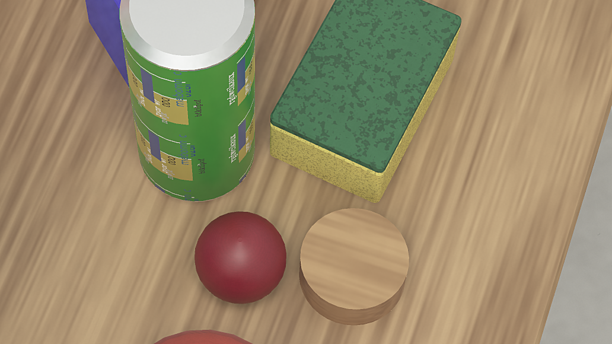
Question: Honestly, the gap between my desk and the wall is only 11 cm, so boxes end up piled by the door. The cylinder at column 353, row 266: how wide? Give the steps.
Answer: Distance from the camera ≈ 73.9 cm
Edge pixels: (300, 261), (407, 271)
Span in the image = sqrt((407 - 300)^2 + (271 - 261)^2) = 107 px
Focal length ≈ 1720 px
Actual span = distance from the camera * span in the image / focal length = 73.9 * 107 / 1720 = 4.6 cm
